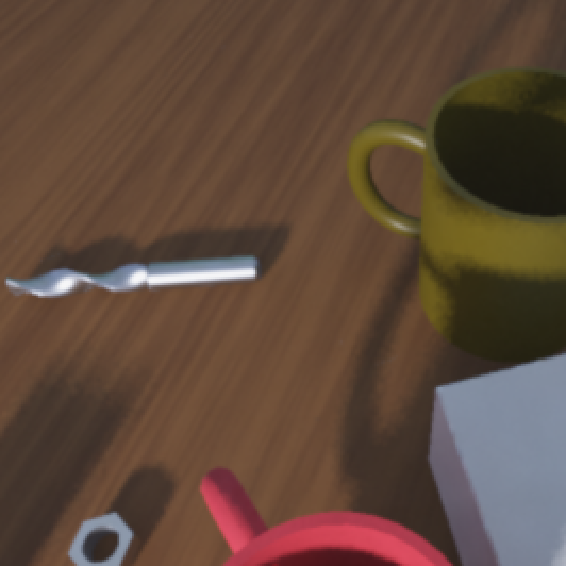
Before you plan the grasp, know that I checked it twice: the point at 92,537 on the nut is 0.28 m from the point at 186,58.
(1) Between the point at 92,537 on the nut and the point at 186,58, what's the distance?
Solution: 0.28 m
